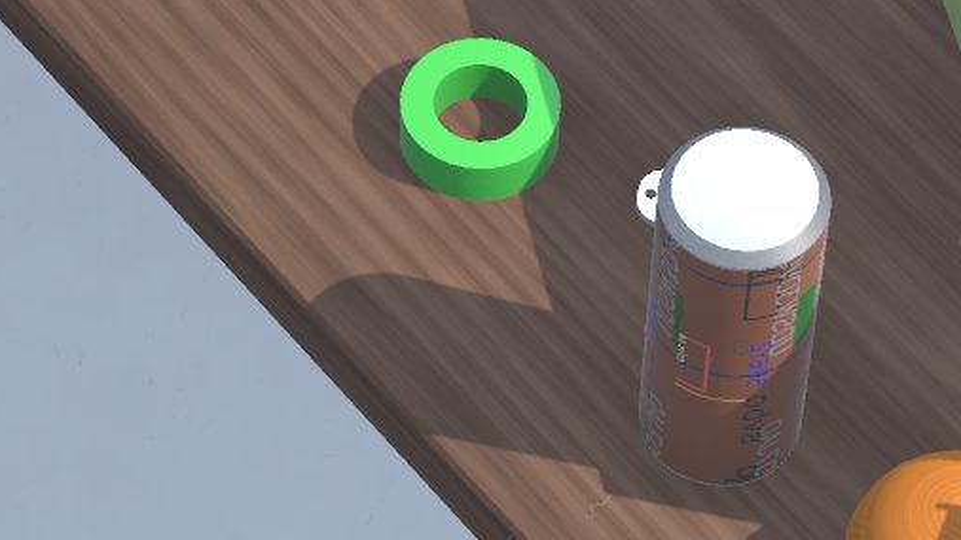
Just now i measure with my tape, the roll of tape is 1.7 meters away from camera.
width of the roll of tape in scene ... 0.05 meters.
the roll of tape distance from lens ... 1.7 meters.
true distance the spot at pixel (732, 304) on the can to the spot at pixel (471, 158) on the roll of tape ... 0.17 meters.
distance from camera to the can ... 1.56 meters.
